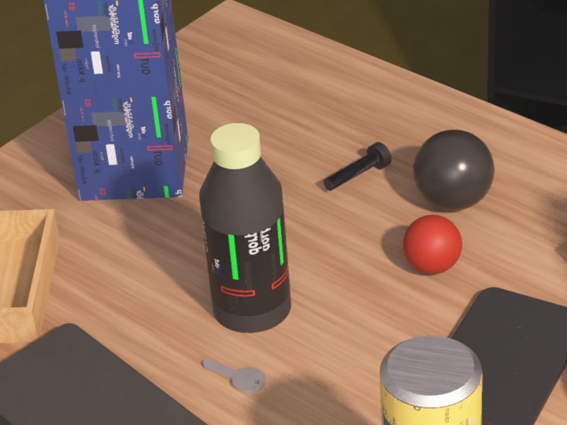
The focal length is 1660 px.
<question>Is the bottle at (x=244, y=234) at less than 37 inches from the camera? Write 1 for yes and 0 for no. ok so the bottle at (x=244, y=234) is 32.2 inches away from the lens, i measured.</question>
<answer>1</answer>
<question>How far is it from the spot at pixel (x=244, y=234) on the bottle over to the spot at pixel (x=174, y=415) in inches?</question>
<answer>3.7 inches</answer>
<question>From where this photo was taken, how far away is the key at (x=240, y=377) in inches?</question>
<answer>32.7 inches</answer>
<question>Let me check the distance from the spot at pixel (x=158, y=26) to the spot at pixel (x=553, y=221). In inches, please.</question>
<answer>9.5 inches</answer>
